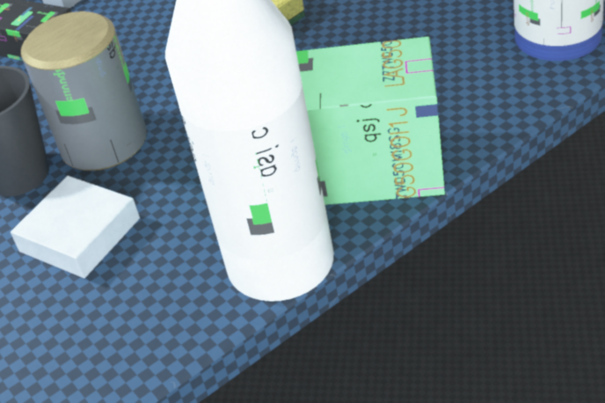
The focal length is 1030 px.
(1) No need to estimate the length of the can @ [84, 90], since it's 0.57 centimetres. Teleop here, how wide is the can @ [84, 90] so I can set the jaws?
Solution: 7.1 centimetres.
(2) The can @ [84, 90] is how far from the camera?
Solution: 77.6 centimetres.
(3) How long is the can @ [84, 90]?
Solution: Roughly 12.6 centimetres. The 0.57 centimetres figure must have the wrong number or unit.
